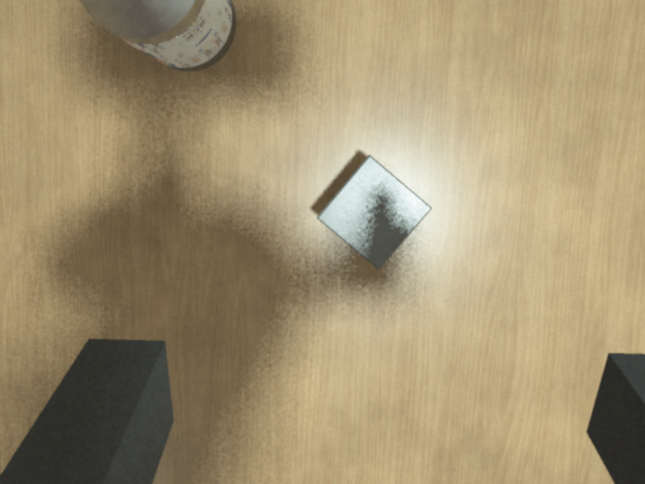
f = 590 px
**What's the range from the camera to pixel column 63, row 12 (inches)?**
14.6 inches

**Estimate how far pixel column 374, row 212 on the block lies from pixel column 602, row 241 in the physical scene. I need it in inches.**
6.1 inches

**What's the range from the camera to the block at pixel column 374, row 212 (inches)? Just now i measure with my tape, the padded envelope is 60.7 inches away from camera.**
13.1 inches

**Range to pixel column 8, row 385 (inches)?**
15.7 inches

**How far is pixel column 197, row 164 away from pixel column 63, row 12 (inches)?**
4.9 inches

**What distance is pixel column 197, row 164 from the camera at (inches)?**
14.9 inches

